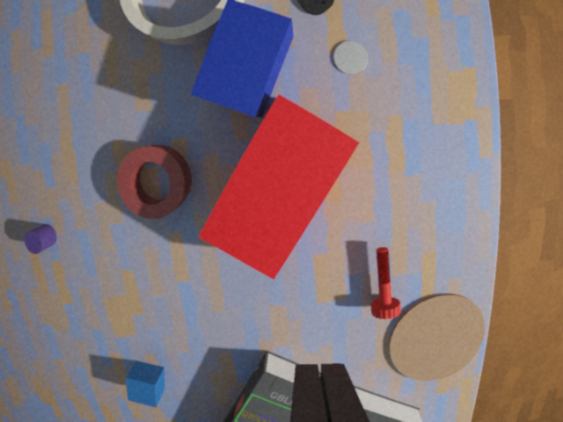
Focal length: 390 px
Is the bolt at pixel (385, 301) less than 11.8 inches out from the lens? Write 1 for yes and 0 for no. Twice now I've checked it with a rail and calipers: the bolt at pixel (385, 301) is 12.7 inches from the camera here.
0.

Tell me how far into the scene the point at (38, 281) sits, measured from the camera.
Roughly 14.1 inches.

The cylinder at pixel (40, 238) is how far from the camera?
Roughly 12.5 inches.

